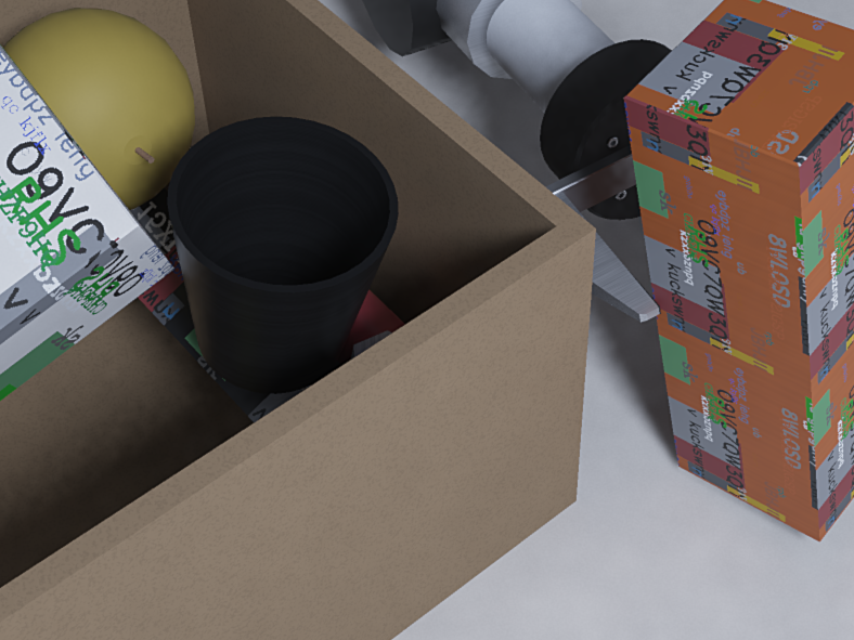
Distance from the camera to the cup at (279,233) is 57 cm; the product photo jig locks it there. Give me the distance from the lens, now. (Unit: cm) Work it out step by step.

Distance from the camera ≈ 57.0 cm, as given
There's nothing to calculate: the depth is 57.0 cm.
